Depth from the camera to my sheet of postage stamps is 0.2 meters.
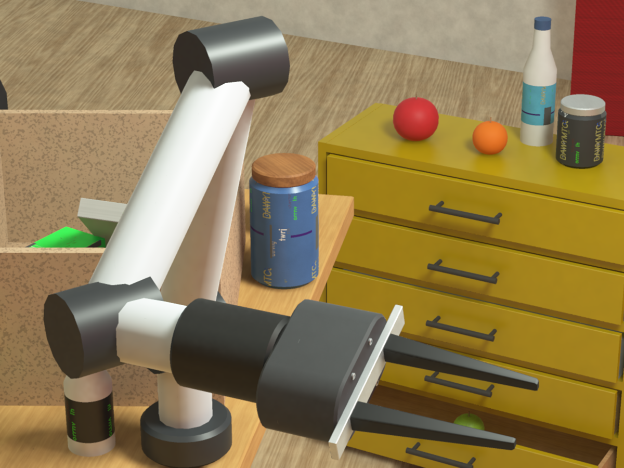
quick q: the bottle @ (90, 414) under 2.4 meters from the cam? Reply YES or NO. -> YES
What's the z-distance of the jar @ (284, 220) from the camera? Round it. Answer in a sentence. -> The camera is 1.9 meters from the jar @ (284, 220).
